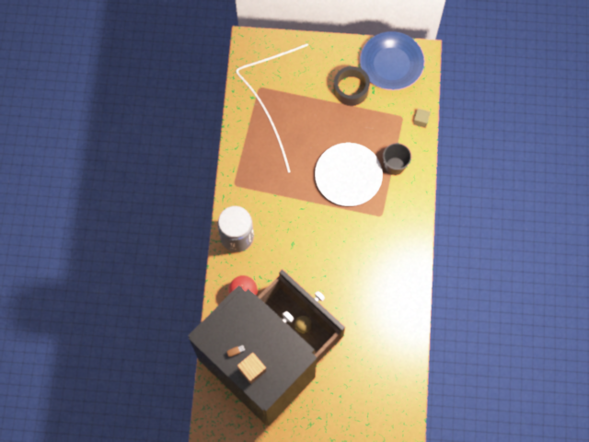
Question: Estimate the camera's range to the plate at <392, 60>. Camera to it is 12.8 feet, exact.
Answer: 12.8 feet.

